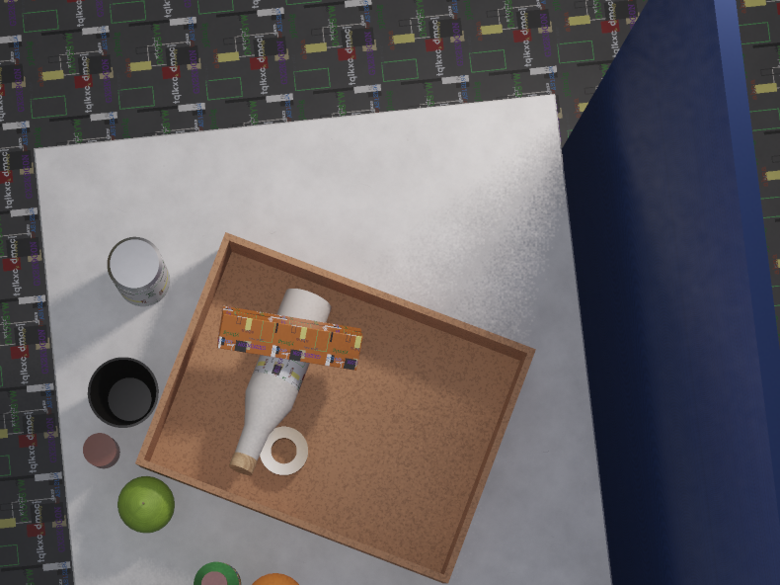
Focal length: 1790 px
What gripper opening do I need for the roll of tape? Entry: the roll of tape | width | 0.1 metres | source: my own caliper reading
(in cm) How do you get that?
Real size = 10.0 cm (from the question)
There's nothing to calculate: the width is 10.0 cm.
